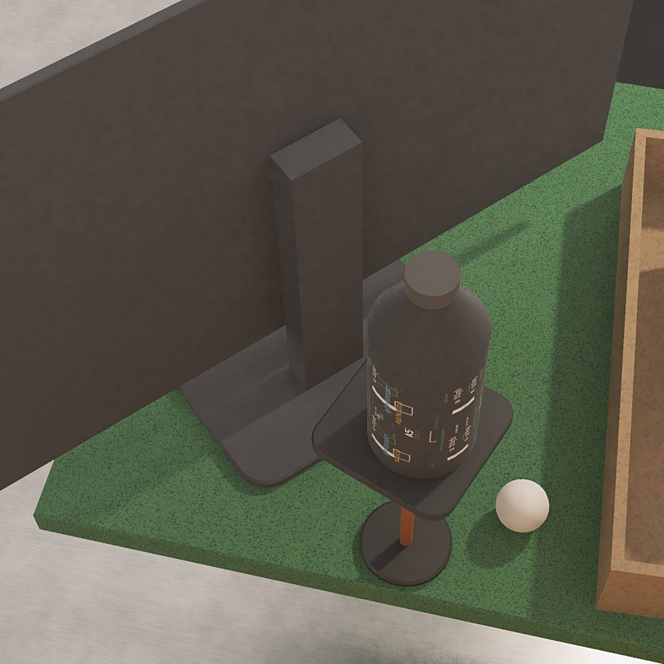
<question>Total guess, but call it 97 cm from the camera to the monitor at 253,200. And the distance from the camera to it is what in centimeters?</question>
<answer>~92 cm</answer>
